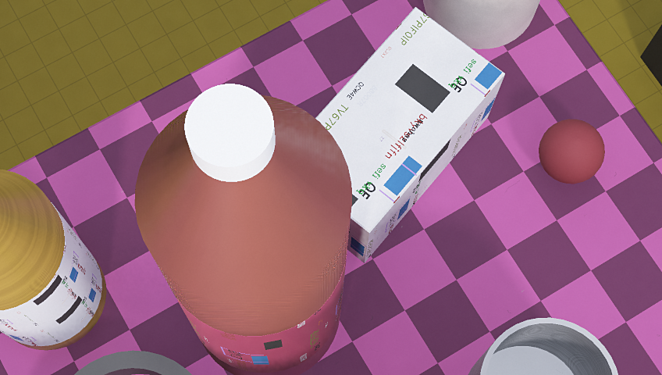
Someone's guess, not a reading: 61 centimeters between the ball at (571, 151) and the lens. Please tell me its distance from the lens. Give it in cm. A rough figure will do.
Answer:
~66 centimeters
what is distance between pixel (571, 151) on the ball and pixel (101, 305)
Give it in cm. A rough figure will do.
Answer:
~30 centimeters
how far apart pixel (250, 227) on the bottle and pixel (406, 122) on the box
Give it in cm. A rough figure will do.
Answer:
~24 centimeters
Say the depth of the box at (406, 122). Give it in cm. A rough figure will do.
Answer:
~63 centimeters
